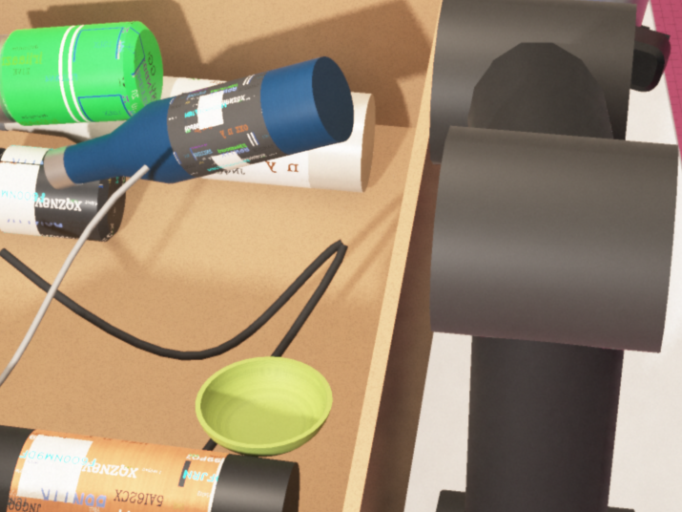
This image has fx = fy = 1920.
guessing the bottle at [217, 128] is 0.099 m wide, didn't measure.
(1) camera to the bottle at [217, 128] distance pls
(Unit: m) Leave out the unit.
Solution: 1.309
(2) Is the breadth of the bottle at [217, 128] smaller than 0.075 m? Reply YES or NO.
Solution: YES
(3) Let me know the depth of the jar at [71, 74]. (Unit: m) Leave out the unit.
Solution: 1.393
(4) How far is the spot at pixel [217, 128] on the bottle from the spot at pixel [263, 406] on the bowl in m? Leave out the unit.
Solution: 0.226
